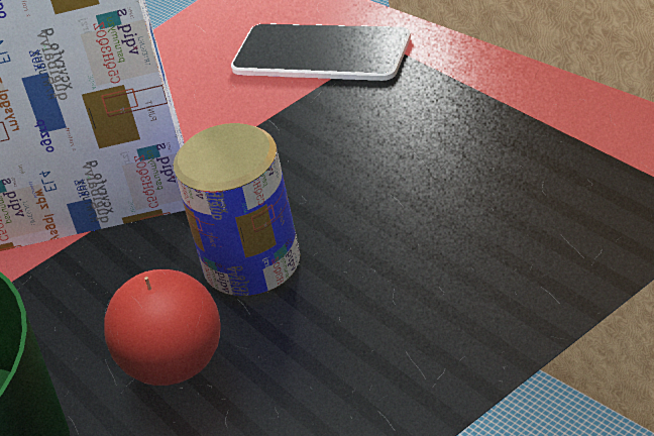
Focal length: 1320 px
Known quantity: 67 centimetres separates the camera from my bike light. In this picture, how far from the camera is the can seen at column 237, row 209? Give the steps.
Actual size ≈ 12.6 cm
Edges: (217, 125), (255, 294)
Size in the image = √((255 − 217)² + (294 − 125)²) = 173 px
Depth = focal length × actual size ÷ size in the image = 1320 × 12.6 ÷ 173 = 96.1 cm
